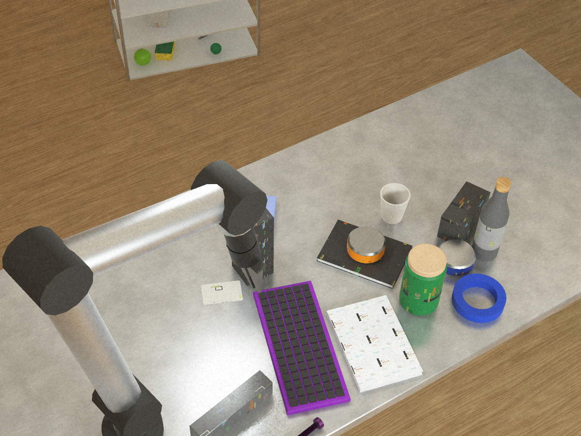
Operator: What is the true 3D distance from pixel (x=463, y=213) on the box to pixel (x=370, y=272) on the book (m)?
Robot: 0.25
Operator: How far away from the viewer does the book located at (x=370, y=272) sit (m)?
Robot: 2.06
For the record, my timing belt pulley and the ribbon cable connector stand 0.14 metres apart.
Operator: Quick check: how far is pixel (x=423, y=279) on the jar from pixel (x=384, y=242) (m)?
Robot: 0.2
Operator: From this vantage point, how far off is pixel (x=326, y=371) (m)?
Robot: 1.88
